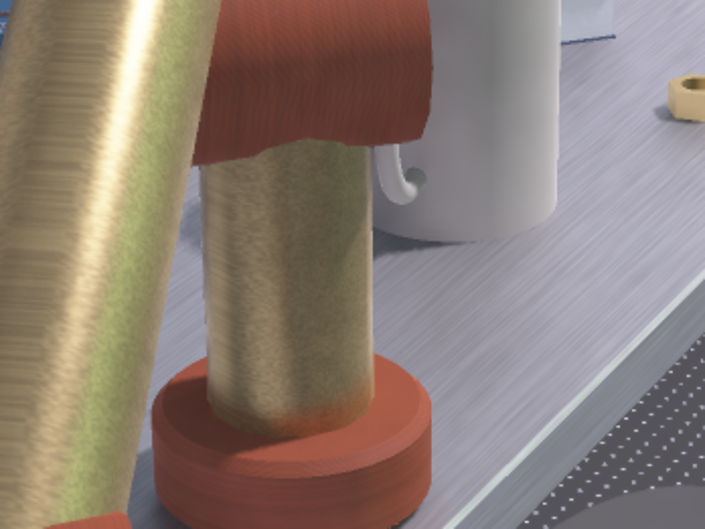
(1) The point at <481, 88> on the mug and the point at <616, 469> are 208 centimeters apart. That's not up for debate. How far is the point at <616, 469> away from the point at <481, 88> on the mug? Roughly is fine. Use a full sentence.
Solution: As the crow flies, the point at <481, 88> on the mug to the point at <616, 469> is 208 centimeters.
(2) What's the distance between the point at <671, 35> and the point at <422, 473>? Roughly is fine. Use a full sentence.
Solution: A string stretched from the point at <671, 35> to the point at <422, 473> would measure 66 centimeters.
